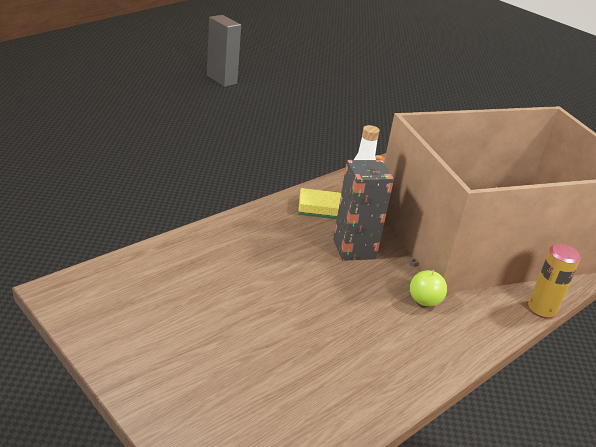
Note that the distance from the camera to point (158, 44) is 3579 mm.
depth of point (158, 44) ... 3579 mm
